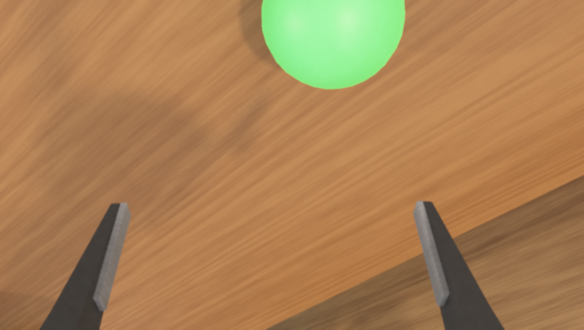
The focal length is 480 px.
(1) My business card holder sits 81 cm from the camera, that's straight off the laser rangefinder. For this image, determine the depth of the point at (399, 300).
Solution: 74 cm
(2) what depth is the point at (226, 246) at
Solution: 39.5 cm
